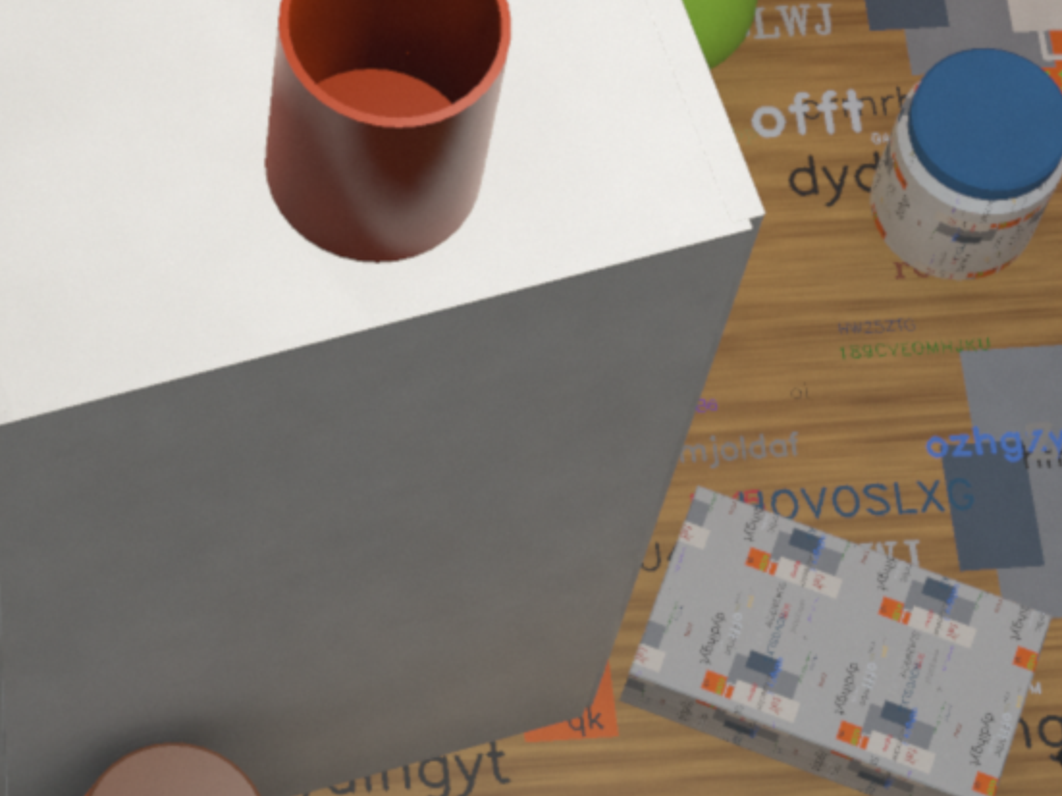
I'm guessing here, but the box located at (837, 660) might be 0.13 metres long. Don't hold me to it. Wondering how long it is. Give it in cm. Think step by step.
Distance from the camera: about 176.5 cm
Opposite edges: (657, 594), (1015, 726)
Span in the image = sqrt((1015 - 657)^2 + (726 - 594)^2) = 382 px
Focal length: about 4160 px
True span = distance from the camera * span in the image / focal length = 176.5 * 382 / 4160 = 16.2 cm
